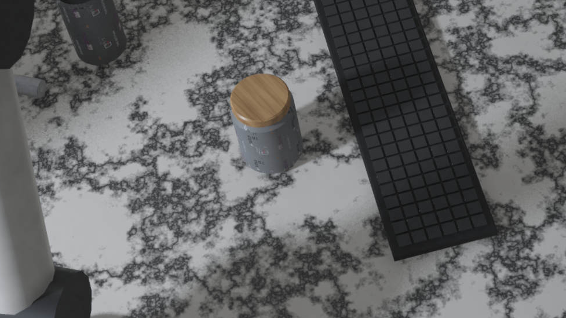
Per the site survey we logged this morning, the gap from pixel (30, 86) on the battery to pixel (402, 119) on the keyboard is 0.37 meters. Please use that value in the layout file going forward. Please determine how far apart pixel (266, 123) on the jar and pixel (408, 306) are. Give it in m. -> It comes to 0.2 meters.
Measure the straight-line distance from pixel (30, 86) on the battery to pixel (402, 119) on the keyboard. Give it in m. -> Using the given value, 0.37 meters.
